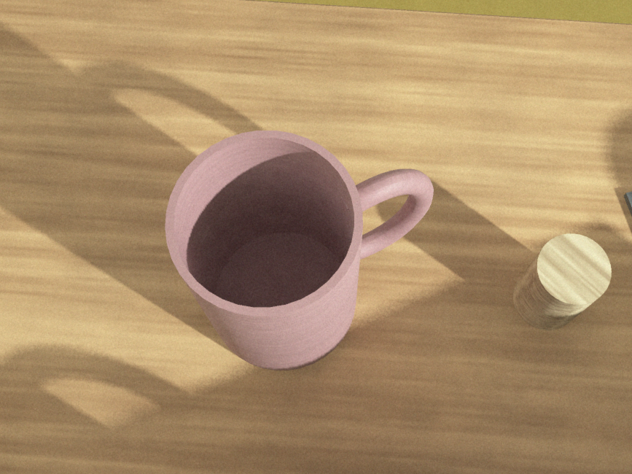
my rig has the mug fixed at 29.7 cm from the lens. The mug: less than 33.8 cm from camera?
Yes.

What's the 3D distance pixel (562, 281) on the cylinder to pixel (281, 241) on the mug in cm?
10

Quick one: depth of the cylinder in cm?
25.7

